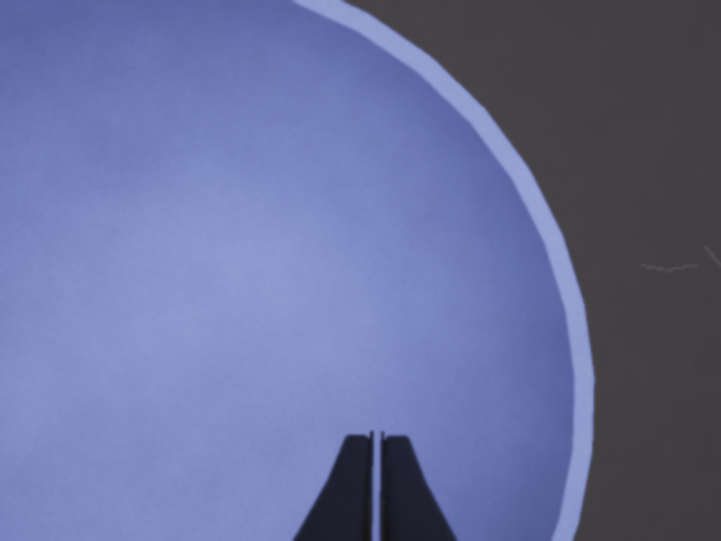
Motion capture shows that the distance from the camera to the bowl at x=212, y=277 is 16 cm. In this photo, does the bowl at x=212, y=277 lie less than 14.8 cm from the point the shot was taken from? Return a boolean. false
